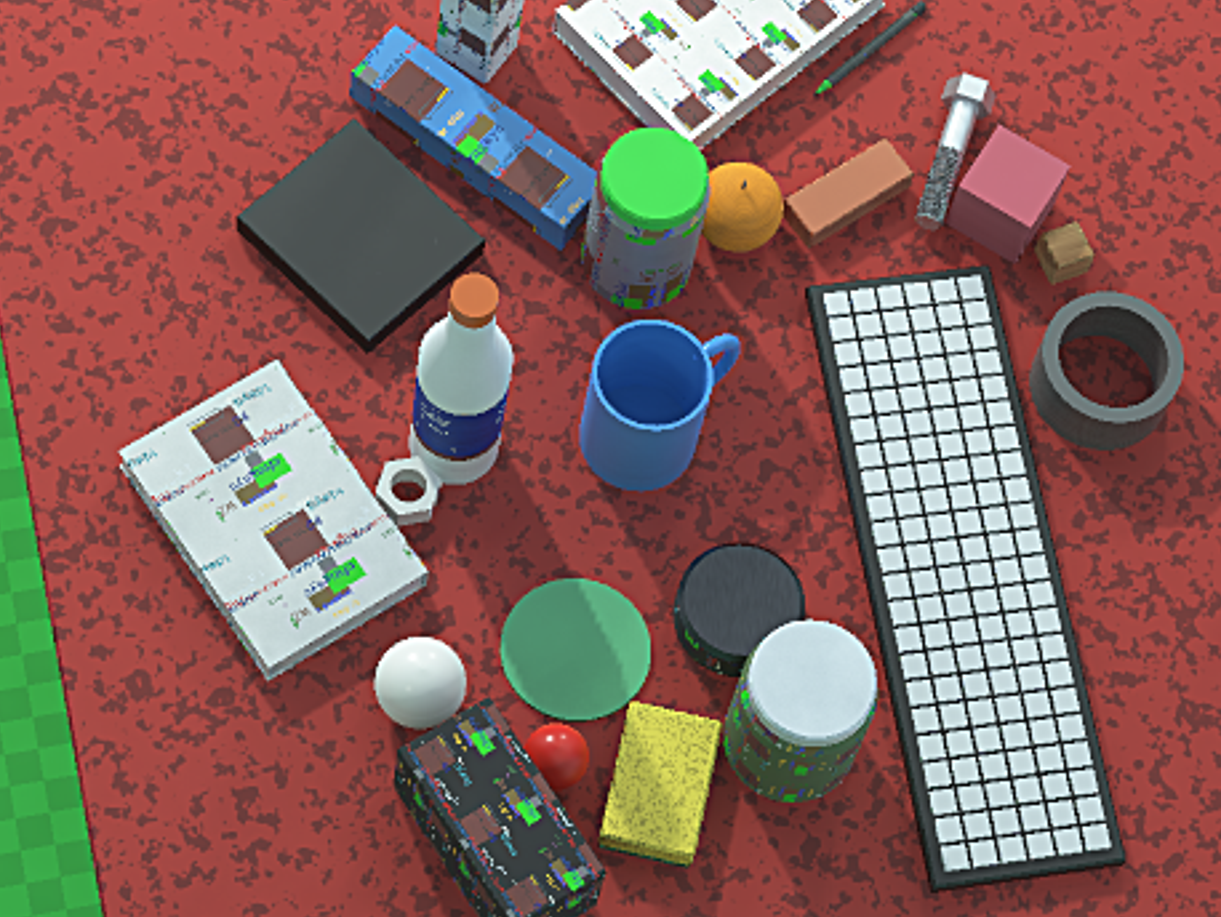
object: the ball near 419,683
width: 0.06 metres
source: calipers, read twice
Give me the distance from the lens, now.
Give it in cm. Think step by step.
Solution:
Real size ≈ 6.0 cm (from the question)
Edge pixels: (377, 683), (465, 683)
Apparent size = 465 − 377 = 88 px
Focal length ≈ 3960 px
Distance = focal length × real size ÷ apparent size = 3960 × 6.0 ÷ 88 = 270.0 cm
